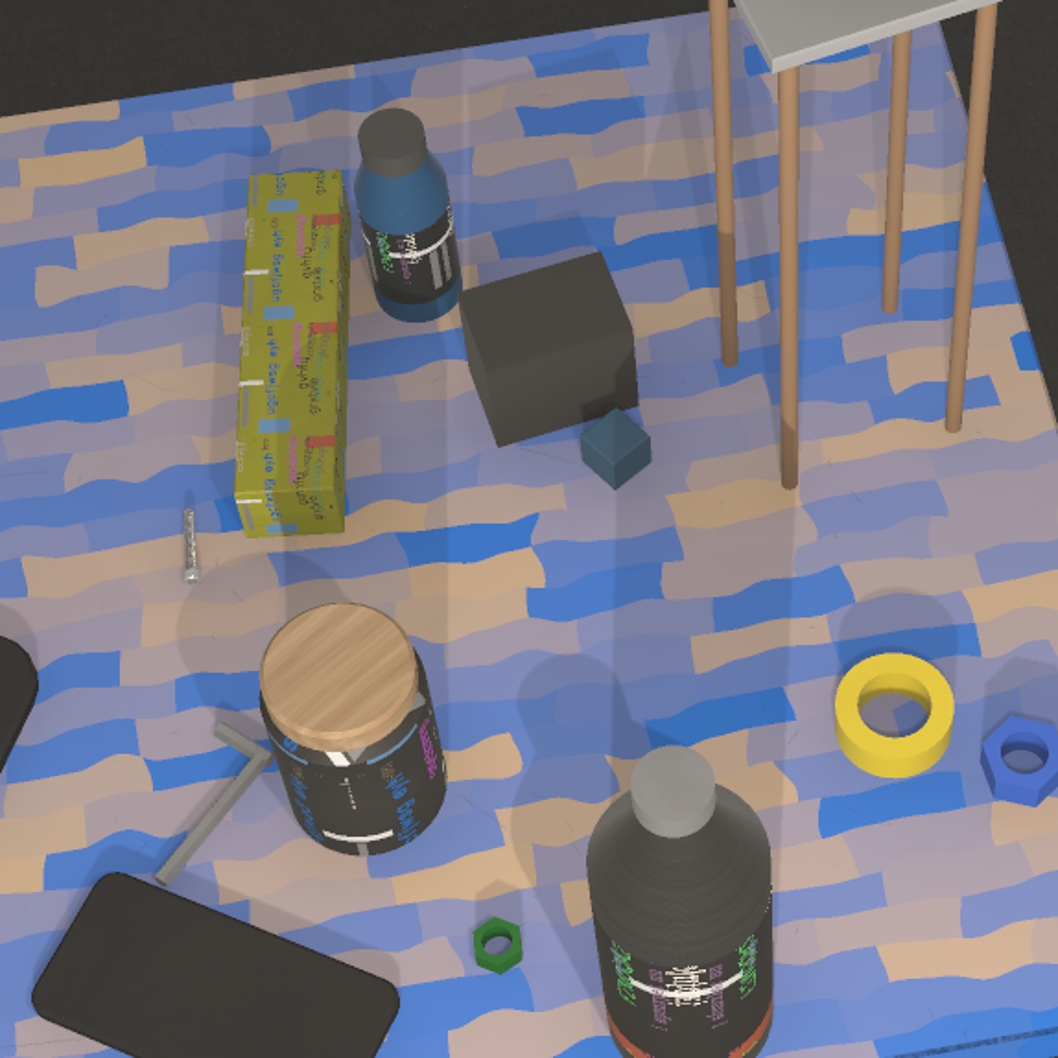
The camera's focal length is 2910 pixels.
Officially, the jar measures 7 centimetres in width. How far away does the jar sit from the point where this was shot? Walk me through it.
Real span ≈ 7.0 cm, as given
Edge pixels: (274, 748), (431, 709)
Span in the image = √((431 - 274)² + (748 - 709)²) = 162 px
Distance = focal length · real span / span in the image = 2910 · 7.0 / 162 = 125.7 cm
